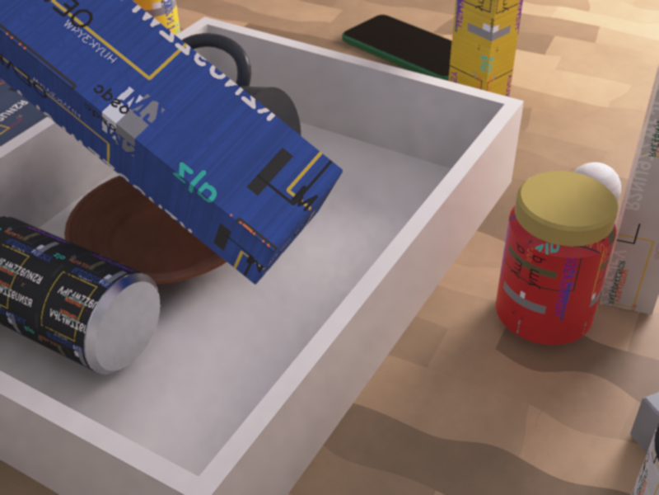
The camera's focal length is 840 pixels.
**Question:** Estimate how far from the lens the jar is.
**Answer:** 49.4 cm.

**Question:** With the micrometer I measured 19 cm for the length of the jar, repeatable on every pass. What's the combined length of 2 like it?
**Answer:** 38 cm.

